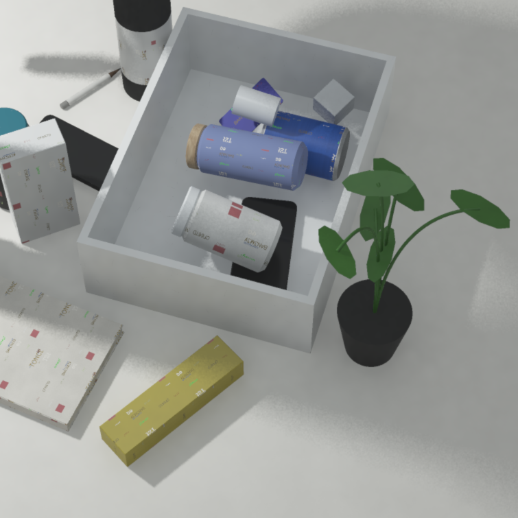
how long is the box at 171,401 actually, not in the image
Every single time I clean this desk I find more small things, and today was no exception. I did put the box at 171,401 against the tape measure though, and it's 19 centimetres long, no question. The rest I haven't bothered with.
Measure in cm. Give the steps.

Physical span = 19.0 cm (your figure)
So the length is 19.0 cm.
